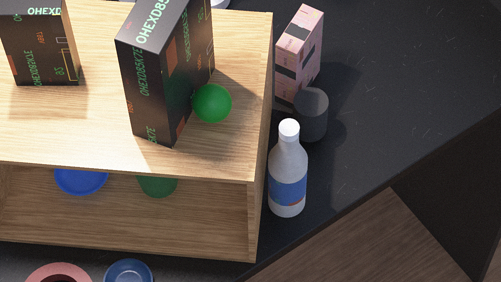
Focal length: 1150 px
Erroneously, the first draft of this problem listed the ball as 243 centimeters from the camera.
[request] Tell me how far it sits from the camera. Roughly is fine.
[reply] 157 centimeters
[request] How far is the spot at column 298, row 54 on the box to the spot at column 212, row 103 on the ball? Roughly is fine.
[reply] 28 centimeters
